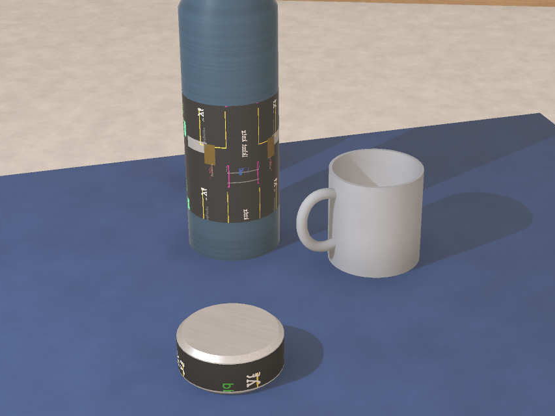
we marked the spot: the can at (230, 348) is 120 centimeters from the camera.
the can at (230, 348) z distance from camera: 120 centimeters
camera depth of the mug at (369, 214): 138.7 centimeters
